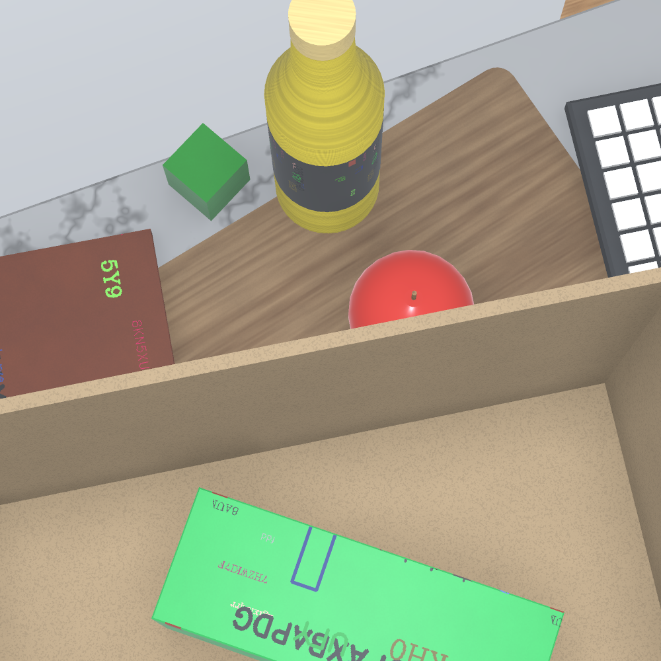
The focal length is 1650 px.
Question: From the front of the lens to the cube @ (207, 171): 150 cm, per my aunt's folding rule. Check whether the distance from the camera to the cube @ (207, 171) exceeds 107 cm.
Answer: yes

